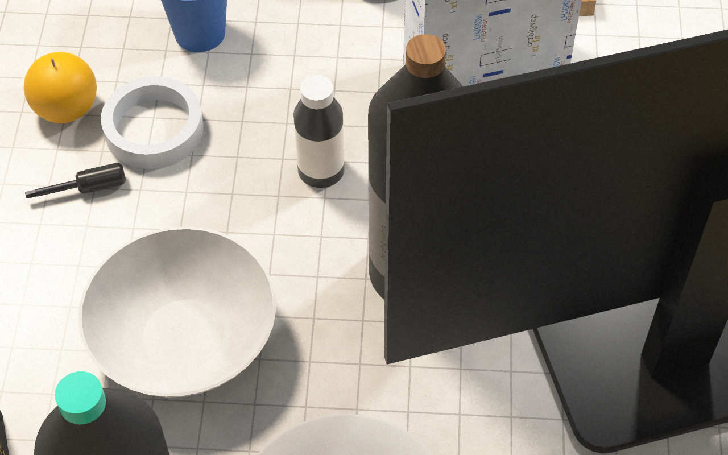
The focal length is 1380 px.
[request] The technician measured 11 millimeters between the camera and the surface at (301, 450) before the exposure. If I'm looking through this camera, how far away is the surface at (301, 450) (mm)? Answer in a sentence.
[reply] About 1179 millimeters, going by the photo. Is 11 millimeters a typo?
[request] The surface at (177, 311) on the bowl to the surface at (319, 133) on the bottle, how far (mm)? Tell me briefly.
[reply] Around 210 millimeters, point to point.
